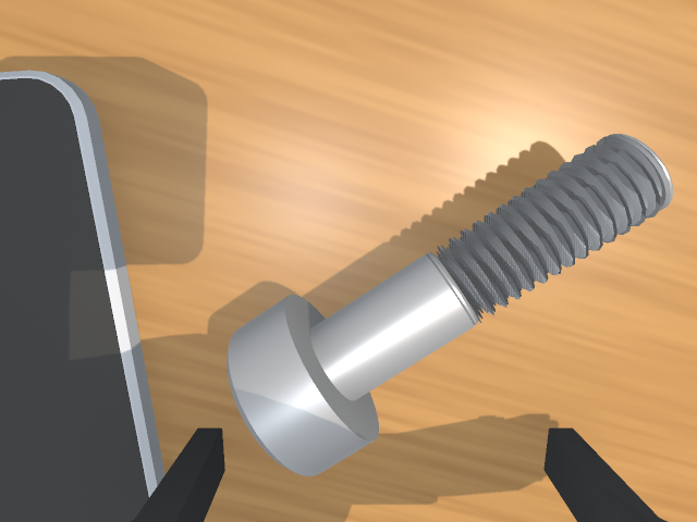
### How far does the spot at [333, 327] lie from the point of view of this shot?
approximately 0.091 m

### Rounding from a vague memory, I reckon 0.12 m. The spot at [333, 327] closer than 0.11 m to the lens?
yep

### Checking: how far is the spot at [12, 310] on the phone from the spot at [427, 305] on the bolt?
approximately 0.103 m

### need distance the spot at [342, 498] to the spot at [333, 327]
approximately 0.069 m

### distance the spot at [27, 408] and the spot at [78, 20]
approximately 0.099 m

